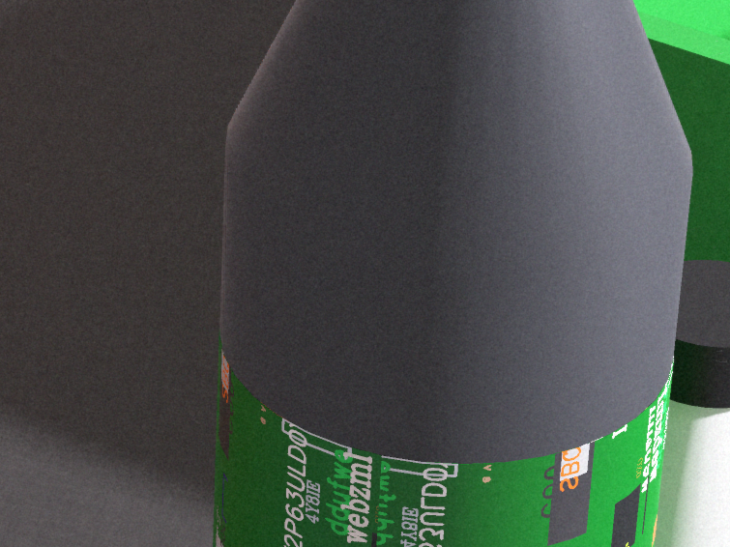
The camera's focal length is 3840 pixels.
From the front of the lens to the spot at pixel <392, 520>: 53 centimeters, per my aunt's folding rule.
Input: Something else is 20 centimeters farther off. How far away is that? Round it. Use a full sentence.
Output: That comes to 73 centimeters.
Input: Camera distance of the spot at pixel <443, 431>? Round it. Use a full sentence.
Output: The camera is separated from the spot at pixel <443, 431> by 52 centimeters.
